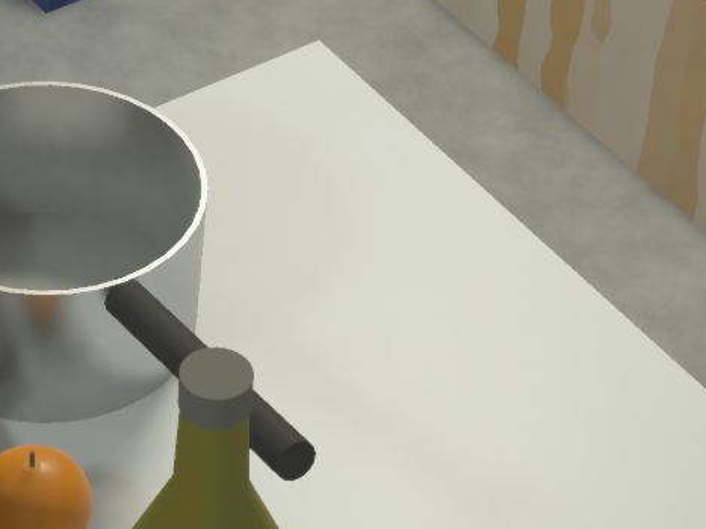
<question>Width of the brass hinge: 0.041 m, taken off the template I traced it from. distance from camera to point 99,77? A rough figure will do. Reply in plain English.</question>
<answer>Seen from the camera, point 99,77 lies at a depth of 3 m.</answer>
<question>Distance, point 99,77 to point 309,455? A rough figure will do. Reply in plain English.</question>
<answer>The distance from point 99,77 to point 309,455 is 1.6 m.</answer>
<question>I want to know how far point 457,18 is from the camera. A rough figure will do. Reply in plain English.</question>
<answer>Point 457,18 has a depth from the camera of 3.1 m.</answer>
